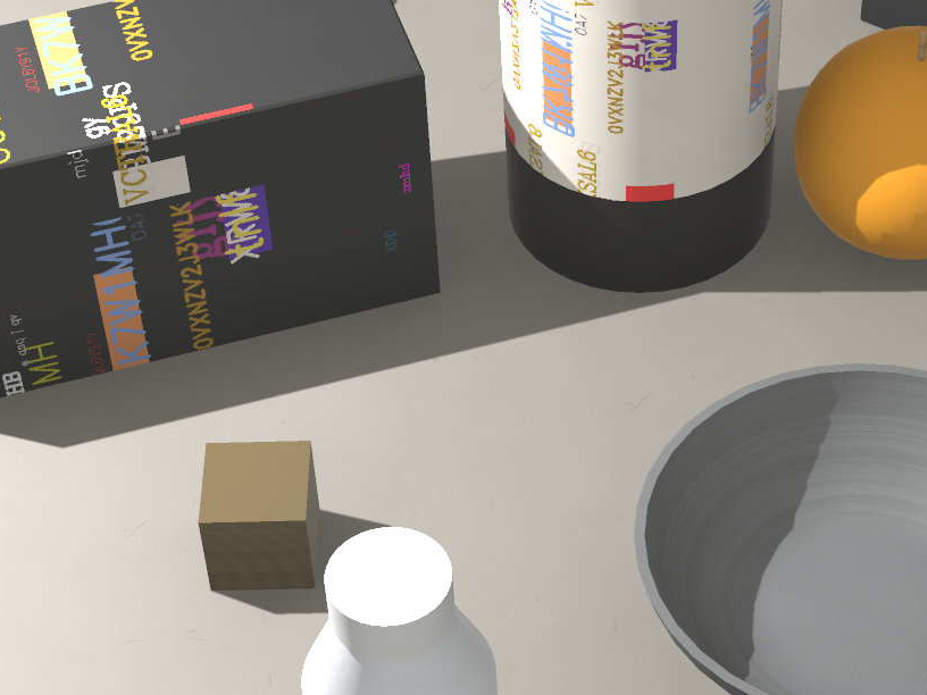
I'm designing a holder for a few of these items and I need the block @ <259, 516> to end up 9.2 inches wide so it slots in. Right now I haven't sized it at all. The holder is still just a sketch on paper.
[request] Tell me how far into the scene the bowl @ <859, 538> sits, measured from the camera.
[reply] approx. 30.8 inches
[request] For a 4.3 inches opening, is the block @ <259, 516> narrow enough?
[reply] yes
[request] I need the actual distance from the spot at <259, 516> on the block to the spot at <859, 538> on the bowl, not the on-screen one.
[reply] approx. 6.9 inches
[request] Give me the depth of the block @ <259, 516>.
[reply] approx. 30 inches
